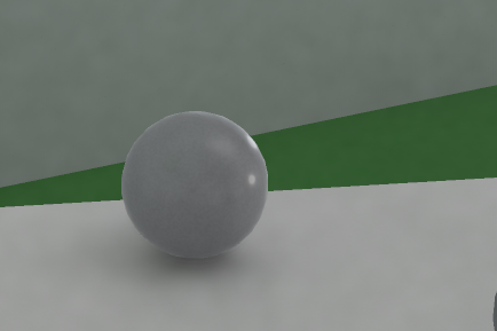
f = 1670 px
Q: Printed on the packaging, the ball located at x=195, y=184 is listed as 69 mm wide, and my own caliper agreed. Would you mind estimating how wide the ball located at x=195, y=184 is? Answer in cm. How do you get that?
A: Real size ≈ 6.9 cm, as given
No estimate is needed, so the answer is 6.9 cm.
